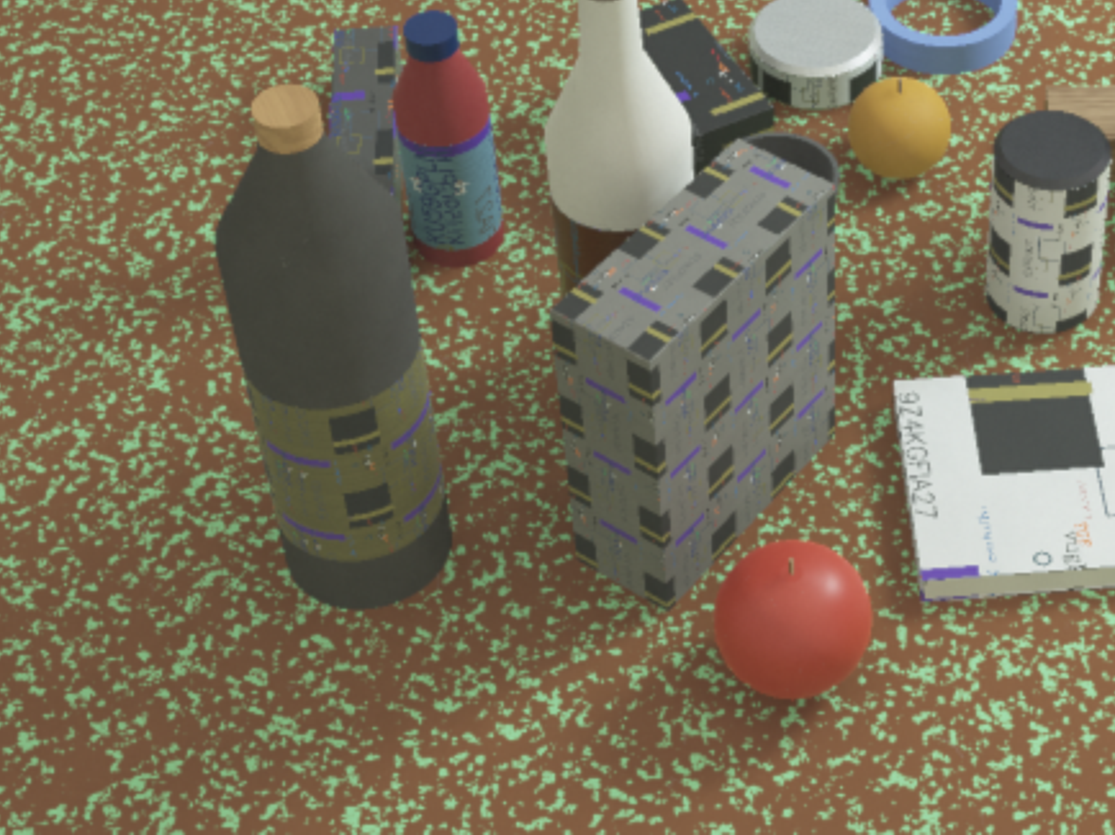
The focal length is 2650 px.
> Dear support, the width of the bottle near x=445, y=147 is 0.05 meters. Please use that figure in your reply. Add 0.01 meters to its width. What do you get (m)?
0.06 meters
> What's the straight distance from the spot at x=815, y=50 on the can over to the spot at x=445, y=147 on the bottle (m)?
roughly 0.25 meters
